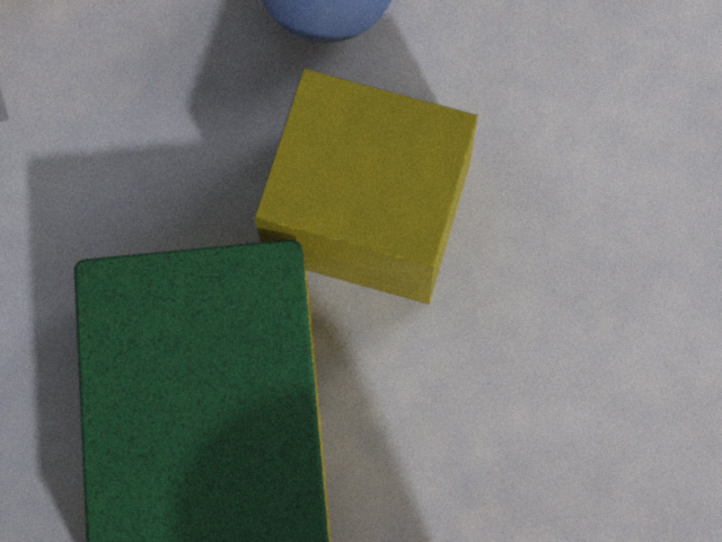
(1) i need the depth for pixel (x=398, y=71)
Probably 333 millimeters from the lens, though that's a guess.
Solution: 473 millimeters
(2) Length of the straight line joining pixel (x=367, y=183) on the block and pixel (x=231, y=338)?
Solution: 56 millimeters
